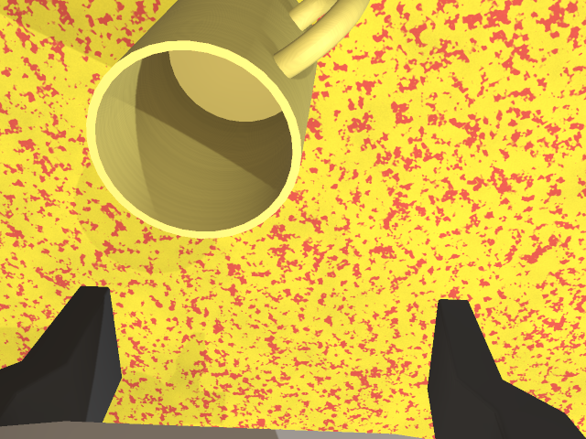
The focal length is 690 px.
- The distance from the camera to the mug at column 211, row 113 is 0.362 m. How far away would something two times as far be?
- 0.724 m.
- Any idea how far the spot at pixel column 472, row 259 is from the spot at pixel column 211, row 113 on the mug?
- 0.171 m.
